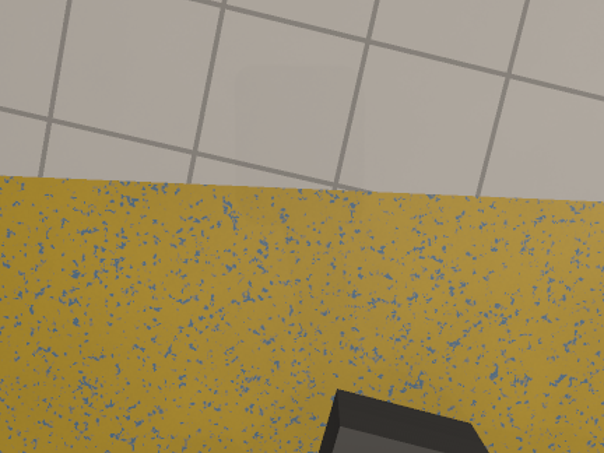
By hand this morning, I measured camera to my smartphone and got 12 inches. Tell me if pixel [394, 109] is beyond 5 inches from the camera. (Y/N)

Y

